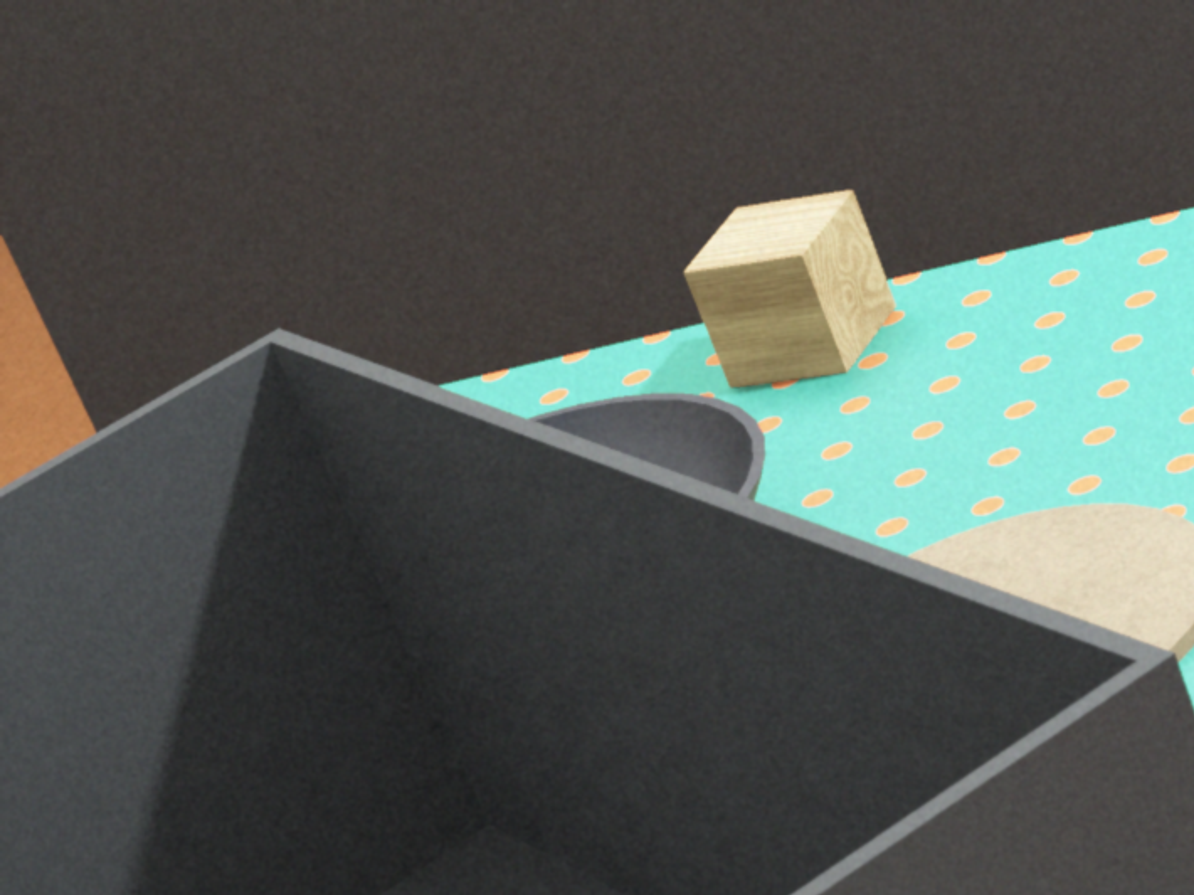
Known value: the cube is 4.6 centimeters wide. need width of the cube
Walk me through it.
Physical size = 4.6 cm (from the question)
No estimate is needed, so the answer is 4.6 cm.
